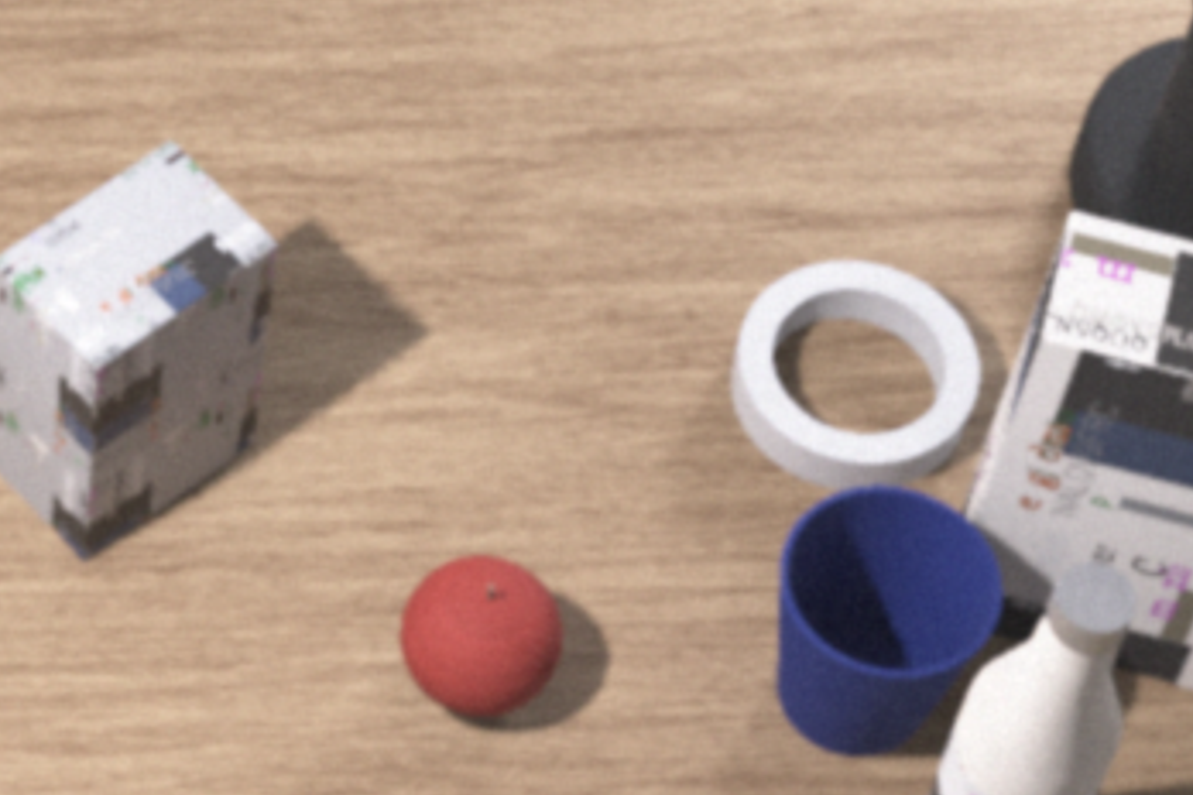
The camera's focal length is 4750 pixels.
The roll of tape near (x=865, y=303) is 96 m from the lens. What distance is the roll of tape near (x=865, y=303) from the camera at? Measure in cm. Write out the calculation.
96 m can't be right, so I'll go by the picture.
Physical size ≈ 10.1 cm
Edges: (742, 339), (967, 414)
Size in pixels = √((967 - 742)² + (414 - 339)²) = 237 px
Distance = focal length · physical size / size in pixels = 4750 · 10.1 / 237 = 202.4 cm
